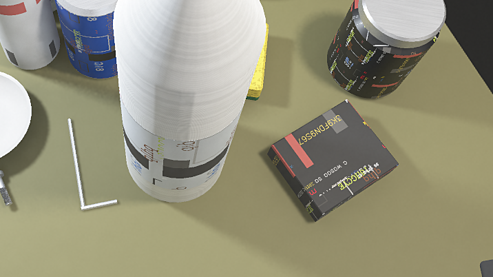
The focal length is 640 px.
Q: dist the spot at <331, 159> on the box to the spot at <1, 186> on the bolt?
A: approx. 282 millimetres
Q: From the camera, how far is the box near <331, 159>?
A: approx. 546 millimetres
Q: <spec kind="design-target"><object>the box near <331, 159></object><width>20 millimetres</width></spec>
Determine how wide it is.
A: approx. 87 millimetres
